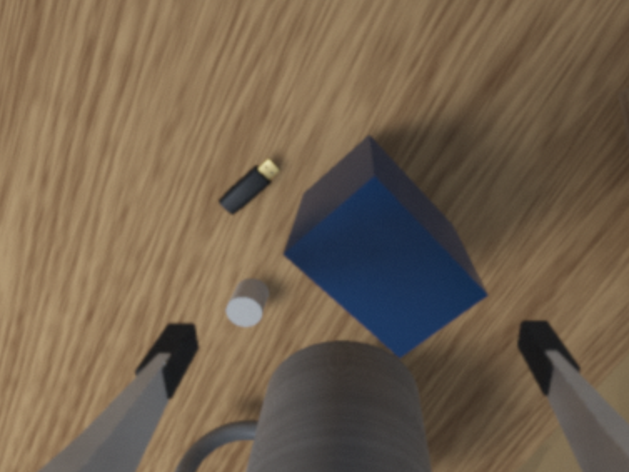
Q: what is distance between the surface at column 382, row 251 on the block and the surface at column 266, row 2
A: approx. 10.9 cm
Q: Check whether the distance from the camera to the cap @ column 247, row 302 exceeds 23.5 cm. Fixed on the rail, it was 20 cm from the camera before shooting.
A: no
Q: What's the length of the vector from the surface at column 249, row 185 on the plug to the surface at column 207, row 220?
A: approx. 3.3 cm
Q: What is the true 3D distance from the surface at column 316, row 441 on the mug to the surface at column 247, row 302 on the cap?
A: approx. 6.6 cm
